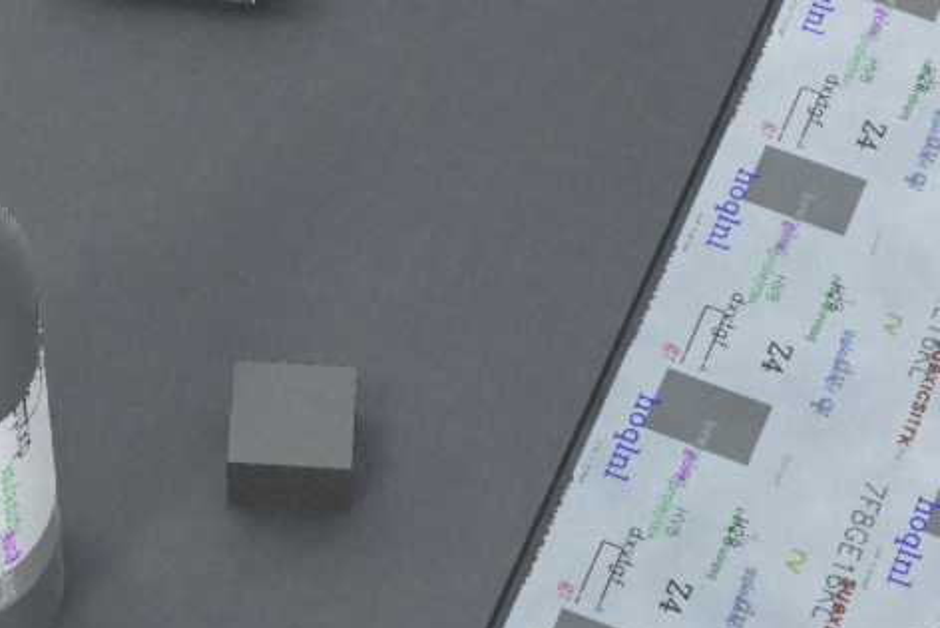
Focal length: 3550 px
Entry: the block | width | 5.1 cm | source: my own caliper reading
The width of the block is 5.1 cm.
